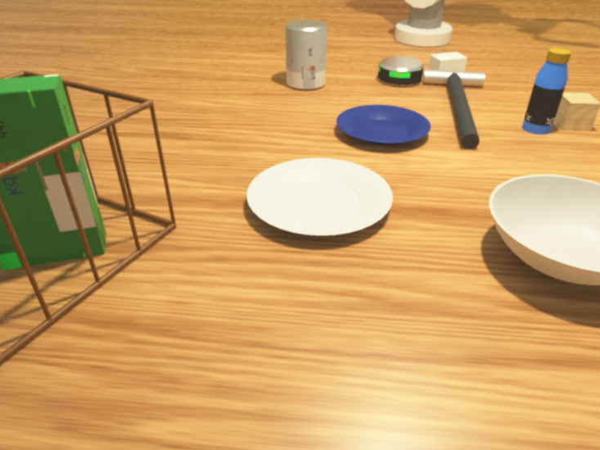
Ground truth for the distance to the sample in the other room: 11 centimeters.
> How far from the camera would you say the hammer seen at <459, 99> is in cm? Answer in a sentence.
It's 79 centimeters away.
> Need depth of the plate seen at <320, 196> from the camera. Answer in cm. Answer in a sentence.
The depth is 58 centimeters.
